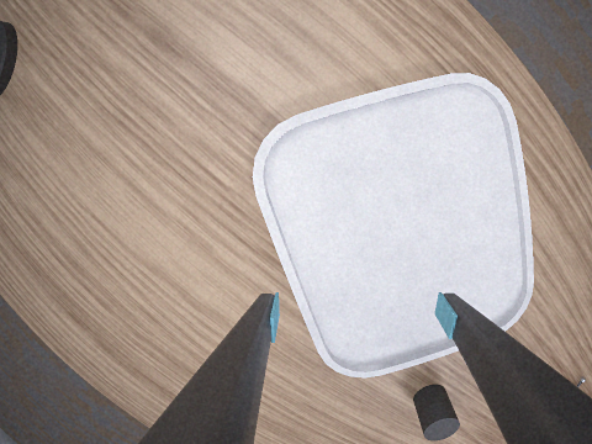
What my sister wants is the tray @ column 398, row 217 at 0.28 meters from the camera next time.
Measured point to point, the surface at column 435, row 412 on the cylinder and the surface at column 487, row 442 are 0.19 meters apart.
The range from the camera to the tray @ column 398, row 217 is 0.247 meters.
